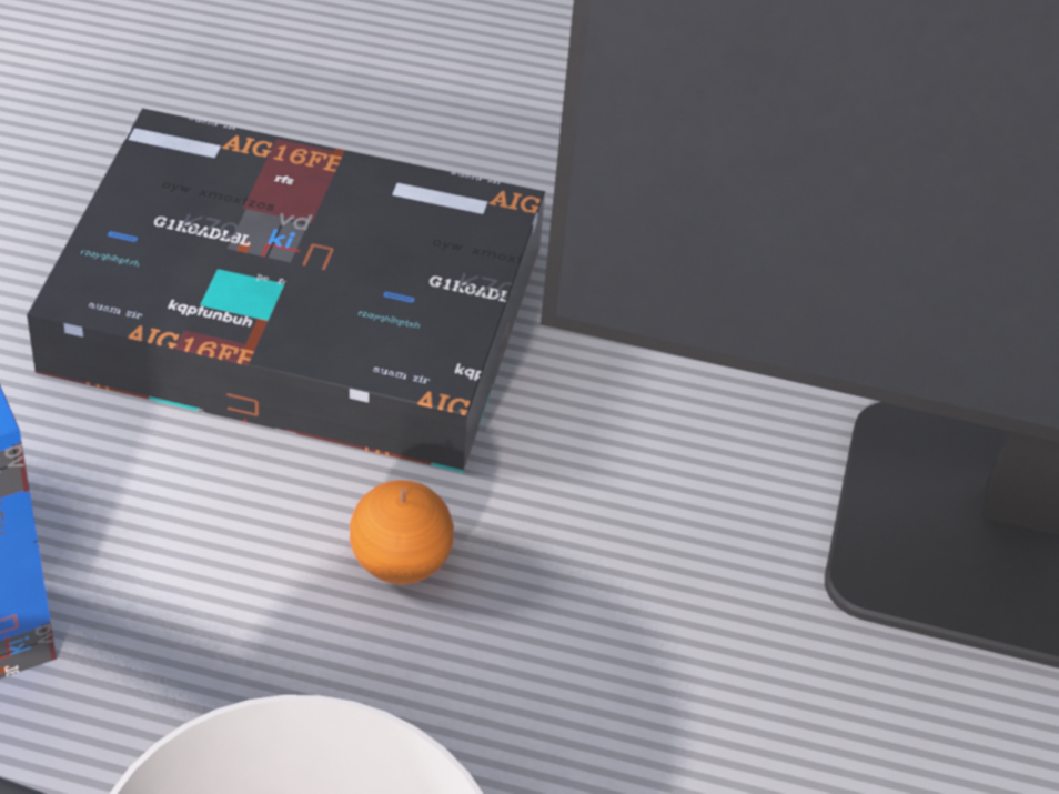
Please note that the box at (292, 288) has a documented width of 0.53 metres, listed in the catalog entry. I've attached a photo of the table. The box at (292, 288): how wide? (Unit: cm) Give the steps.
Physical span: about 53.0 cm (given)
So the width is 53.0 cm.
